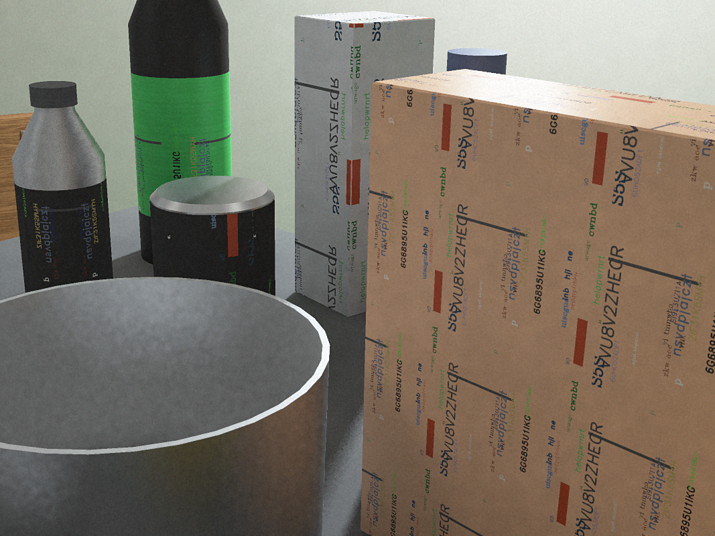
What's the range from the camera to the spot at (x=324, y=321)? 676 millimetres
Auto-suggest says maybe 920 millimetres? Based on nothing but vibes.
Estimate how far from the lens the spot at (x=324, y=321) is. 676 millimetres
